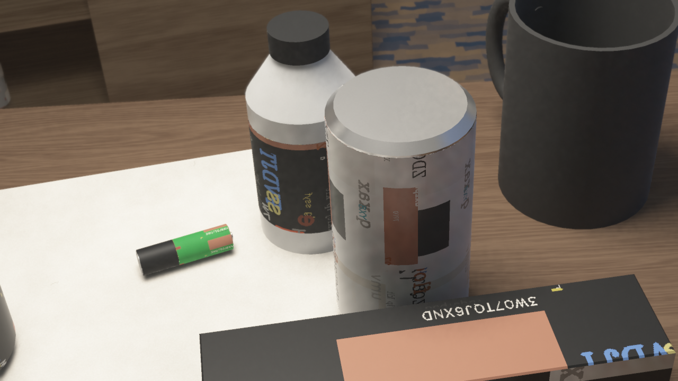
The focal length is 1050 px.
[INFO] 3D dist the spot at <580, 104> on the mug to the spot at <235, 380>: 0.218 metres
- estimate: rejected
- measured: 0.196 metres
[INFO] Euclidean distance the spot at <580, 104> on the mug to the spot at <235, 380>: 0.196 metres
